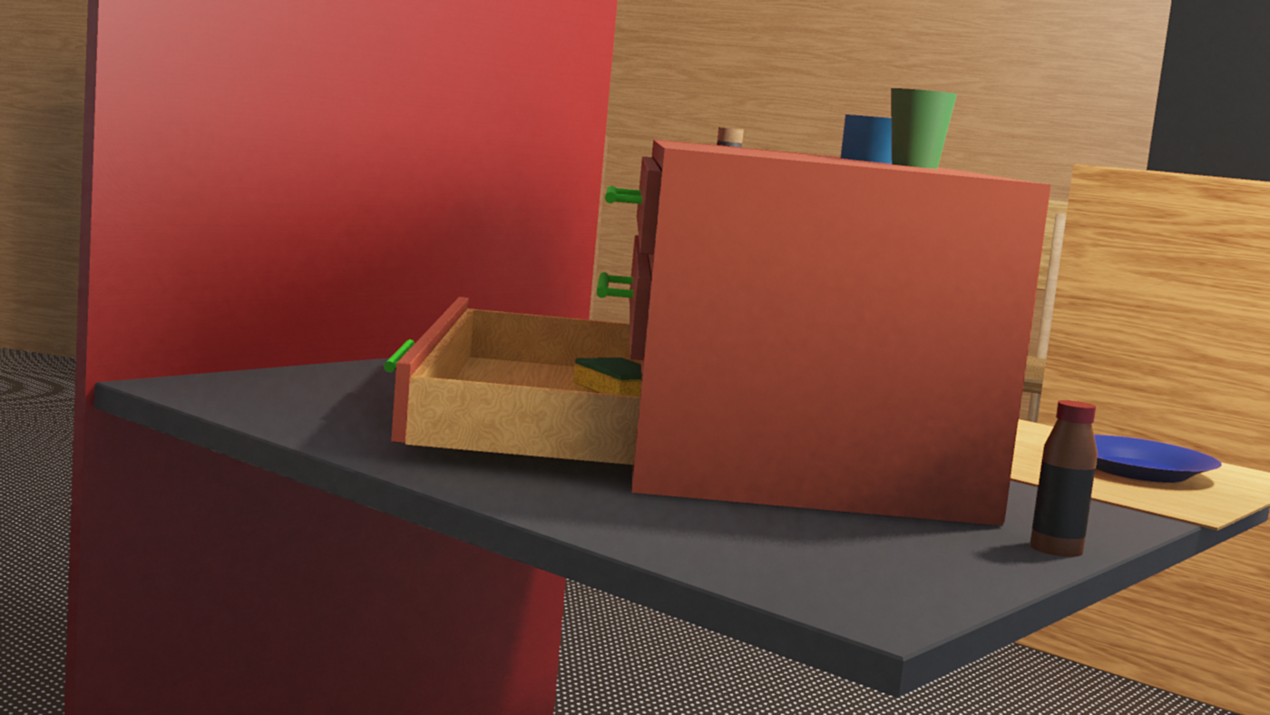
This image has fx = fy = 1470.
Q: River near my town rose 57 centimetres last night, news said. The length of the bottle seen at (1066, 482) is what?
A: About 12.4 centimetres, I think.
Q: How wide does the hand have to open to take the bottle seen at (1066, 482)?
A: Around 4.1 centimetres across.
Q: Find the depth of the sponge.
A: Maybe 155.2 centimetres.
